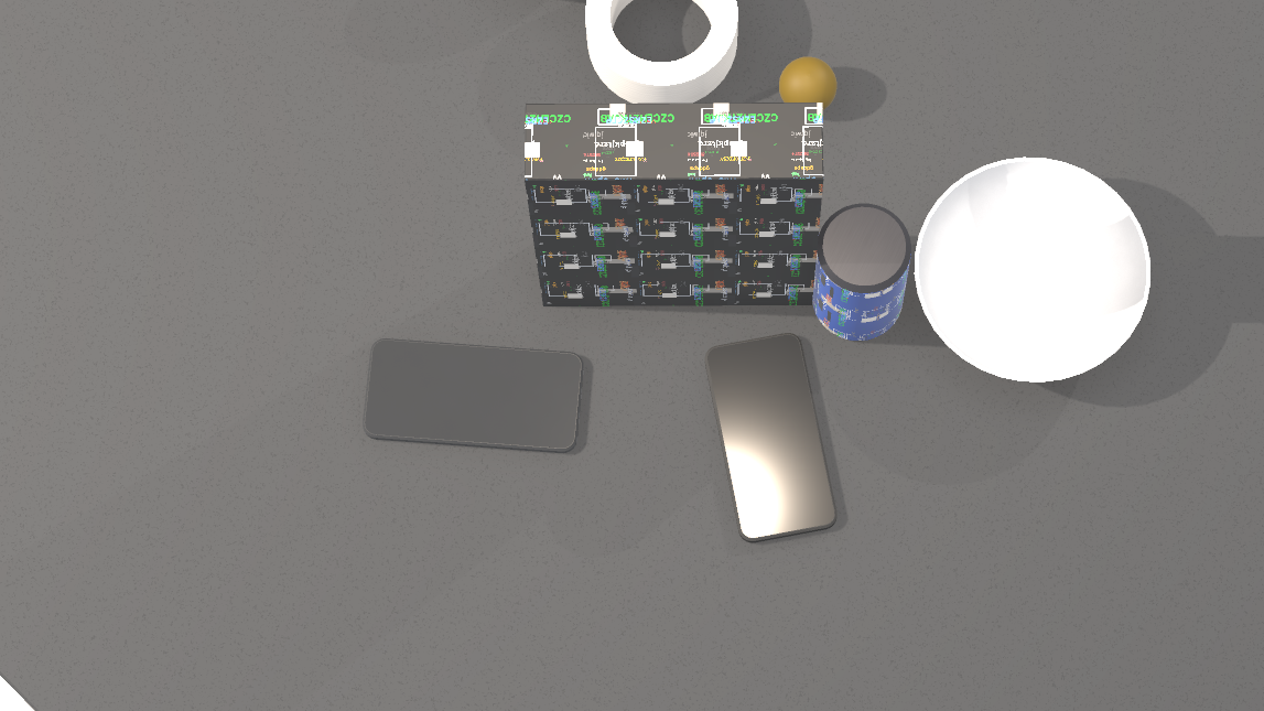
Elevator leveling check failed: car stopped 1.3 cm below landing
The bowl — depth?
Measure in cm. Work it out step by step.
Real size ~ 16.9 cm
Opposite edges: (915, 270), (1149, 270)
Apparent size = 1149 - 915 = 234 px
Focal length ~ 3530 px
Depth = focal length * real size / apparent size = 3530 * 16.9 / 234 = 254.9 cm
